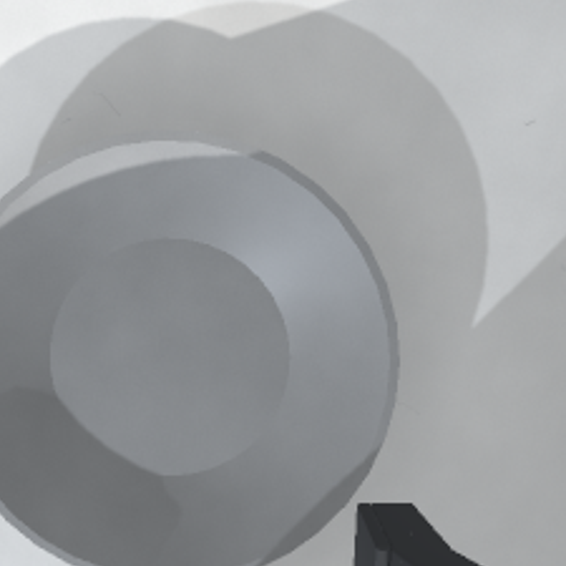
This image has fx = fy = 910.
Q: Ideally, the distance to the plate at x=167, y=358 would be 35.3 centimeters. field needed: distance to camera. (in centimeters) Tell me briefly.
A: Maybe 29.5 centimeters.
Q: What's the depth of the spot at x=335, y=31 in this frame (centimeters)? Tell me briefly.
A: Estimated at 29.6 centimeters.
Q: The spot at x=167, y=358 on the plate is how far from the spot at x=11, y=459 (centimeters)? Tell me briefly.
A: 5.9 centimeters
